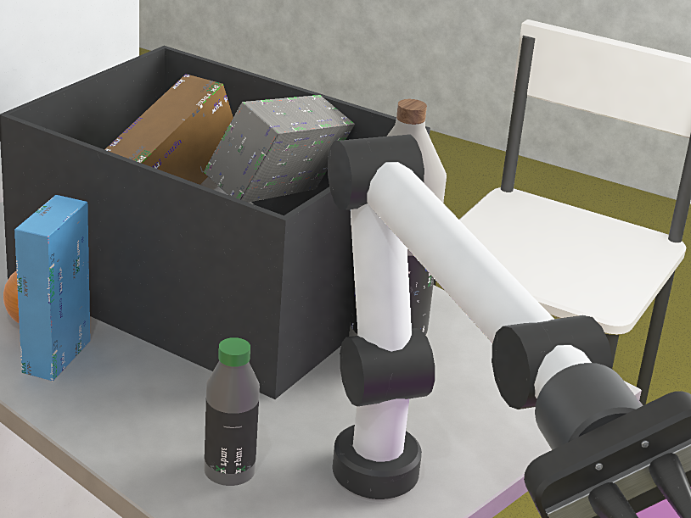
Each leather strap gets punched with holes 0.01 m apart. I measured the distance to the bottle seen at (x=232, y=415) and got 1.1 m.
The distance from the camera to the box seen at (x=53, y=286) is 1.21 m.
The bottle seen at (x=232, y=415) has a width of 0.04 m.
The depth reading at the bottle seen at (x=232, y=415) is 1.1 m.
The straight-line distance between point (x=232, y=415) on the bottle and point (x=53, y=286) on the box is 0.23 m.
